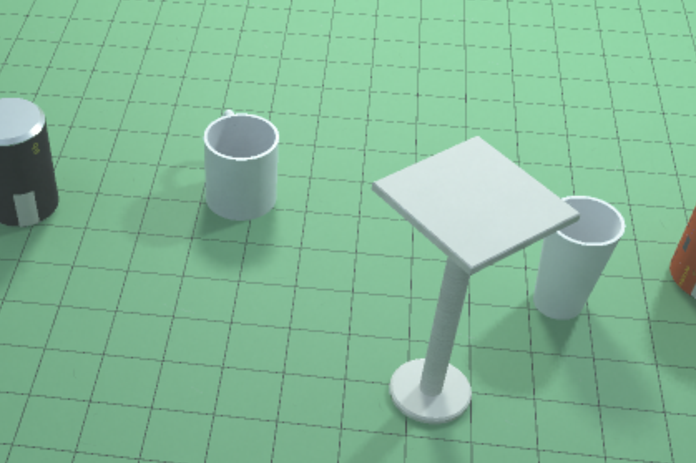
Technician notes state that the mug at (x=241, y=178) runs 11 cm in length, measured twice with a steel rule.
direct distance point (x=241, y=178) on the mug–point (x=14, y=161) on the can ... 22.8 cm
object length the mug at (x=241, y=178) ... 11 cm
